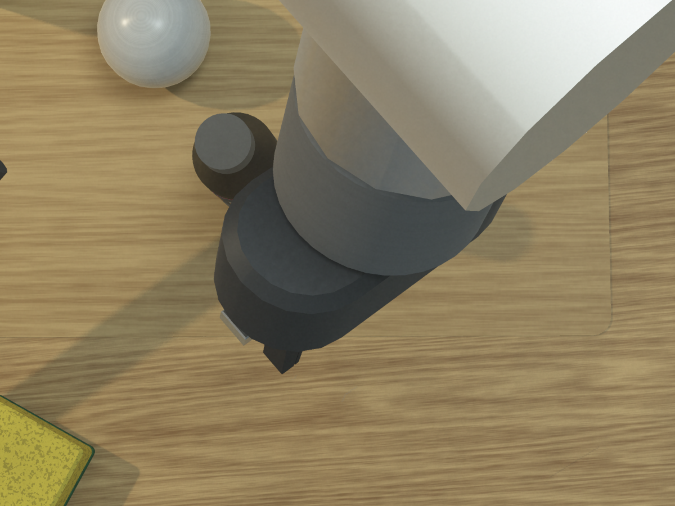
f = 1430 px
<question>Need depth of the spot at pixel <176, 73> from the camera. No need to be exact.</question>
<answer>Around 83 cm.</answer>
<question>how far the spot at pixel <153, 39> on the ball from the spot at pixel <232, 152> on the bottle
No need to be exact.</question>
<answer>My estimate is 11 cm.</answer>
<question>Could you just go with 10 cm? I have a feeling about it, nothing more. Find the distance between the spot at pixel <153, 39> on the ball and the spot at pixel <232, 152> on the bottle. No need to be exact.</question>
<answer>Approximately 11 cm.</answer>
